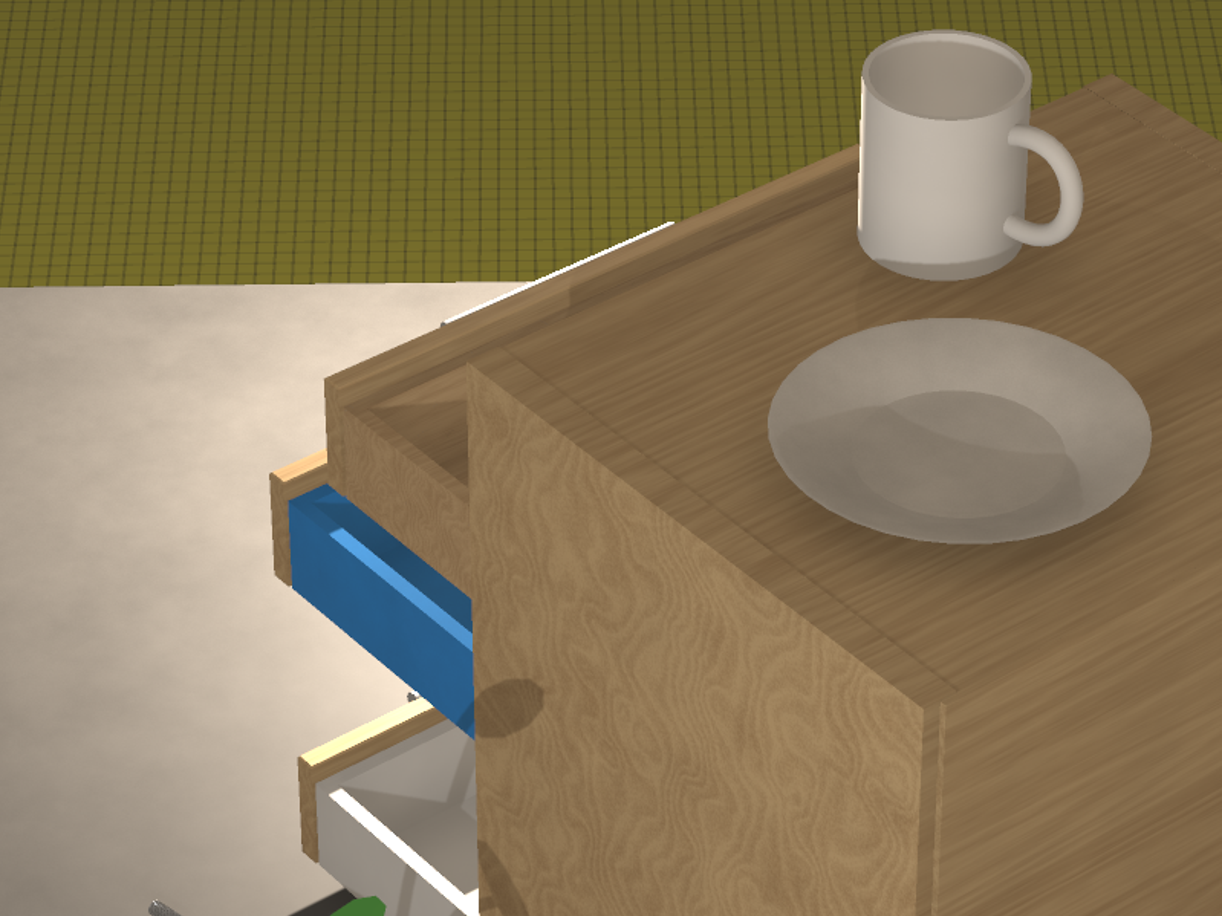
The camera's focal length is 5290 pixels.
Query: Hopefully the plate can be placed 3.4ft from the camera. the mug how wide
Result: 0.3ft
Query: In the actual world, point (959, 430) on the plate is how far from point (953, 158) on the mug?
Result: 0.4ft
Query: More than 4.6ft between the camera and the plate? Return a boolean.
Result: True
